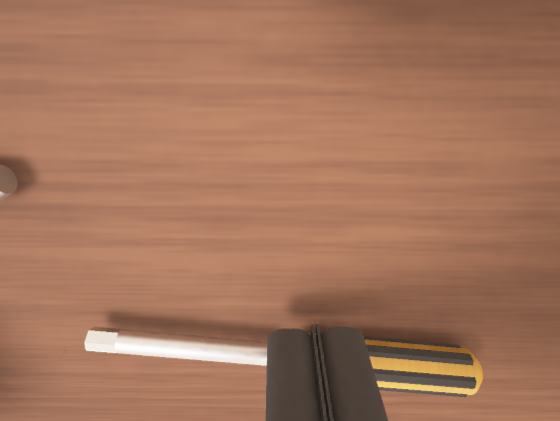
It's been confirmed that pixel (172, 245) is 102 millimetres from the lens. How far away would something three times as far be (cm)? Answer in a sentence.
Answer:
That comes to 30.6 centimetres.
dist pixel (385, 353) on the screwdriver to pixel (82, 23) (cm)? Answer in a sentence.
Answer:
It comes to 12.5 centimetres.
